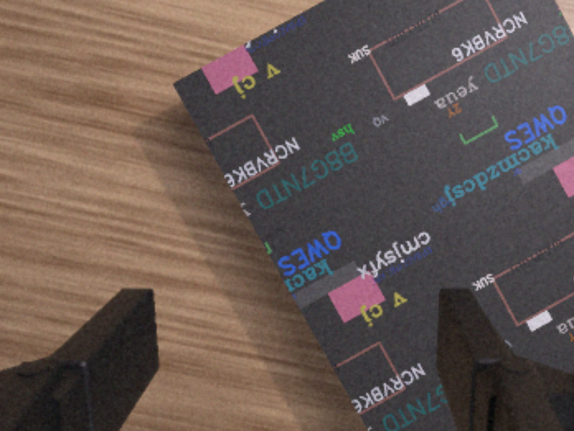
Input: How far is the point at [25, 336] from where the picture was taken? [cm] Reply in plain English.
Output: 28 centimetres, roughly.
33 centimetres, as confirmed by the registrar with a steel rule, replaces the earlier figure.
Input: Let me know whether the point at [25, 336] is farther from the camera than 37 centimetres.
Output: No
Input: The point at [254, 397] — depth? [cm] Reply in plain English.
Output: 32 centimetres from the camera.
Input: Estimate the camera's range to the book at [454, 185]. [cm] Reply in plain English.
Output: 27 centimetres from the camera.
